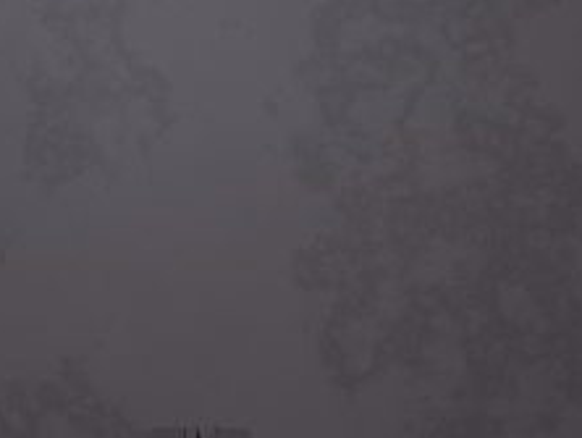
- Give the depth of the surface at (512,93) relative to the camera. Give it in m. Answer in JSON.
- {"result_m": 0.172}
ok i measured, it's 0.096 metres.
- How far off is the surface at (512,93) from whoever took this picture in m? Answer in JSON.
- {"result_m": 0.096}
